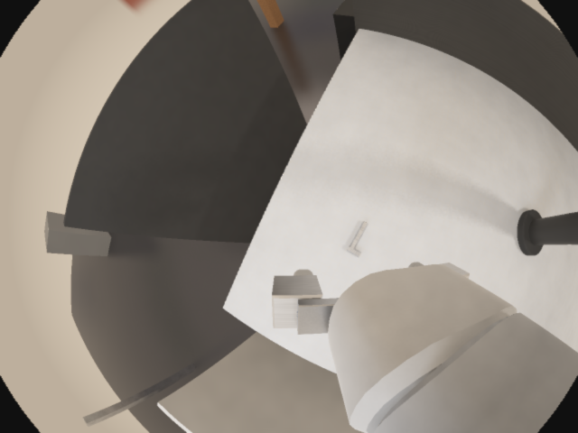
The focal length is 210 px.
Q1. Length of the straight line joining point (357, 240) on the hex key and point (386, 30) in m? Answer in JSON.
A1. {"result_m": 0.537}

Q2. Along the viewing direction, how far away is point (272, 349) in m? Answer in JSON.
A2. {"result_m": 0.68}

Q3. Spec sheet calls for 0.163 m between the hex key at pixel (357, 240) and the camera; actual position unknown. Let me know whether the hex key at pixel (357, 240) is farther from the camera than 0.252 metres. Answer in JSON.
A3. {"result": true}

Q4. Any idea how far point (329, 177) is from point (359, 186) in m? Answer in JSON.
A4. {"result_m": 0.054}

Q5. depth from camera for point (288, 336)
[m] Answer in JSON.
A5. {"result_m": 0.316}

